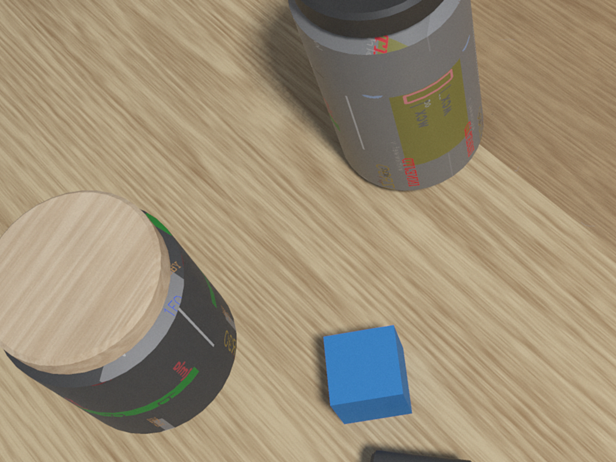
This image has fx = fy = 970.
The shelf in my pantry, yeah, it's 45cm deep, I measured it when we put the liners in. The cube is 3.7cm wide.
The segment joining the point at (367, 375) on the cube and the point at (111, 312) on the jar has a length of 12.1cm.
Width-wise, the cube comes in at 3.7cm.
